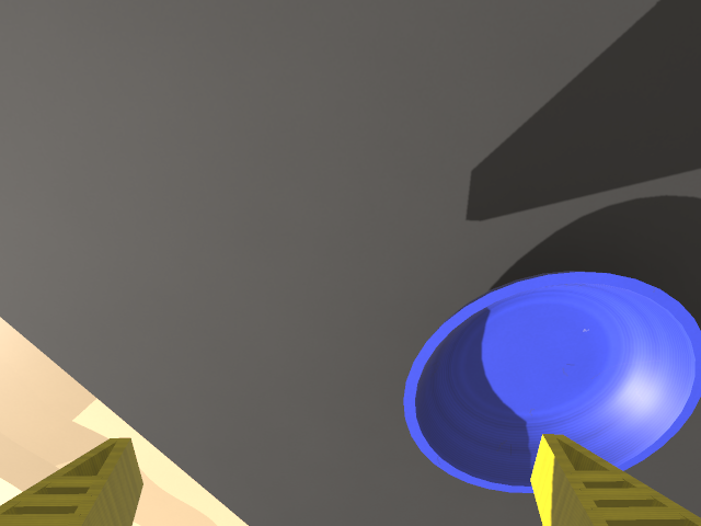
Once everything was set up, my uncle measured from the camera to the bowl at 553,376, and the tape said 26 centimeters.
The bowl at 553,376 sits 26 centimeters from the camera.
